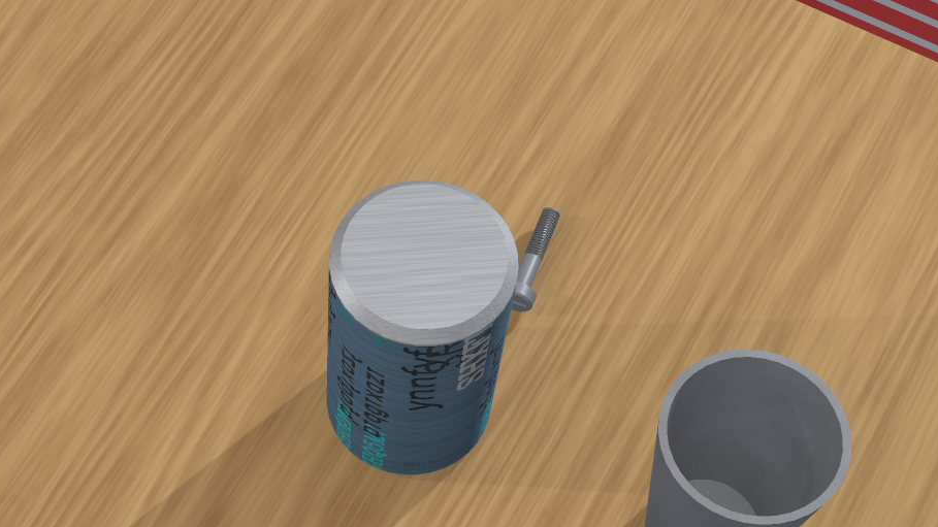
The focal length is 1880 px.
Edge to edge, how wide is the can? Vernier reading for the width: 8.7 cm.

8.7 cm

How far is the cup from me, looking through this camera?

100.2 cm

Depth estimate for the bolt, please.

107.6 cm

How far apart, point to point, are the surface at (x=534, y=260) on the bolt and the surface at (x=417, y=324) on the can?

21 cm

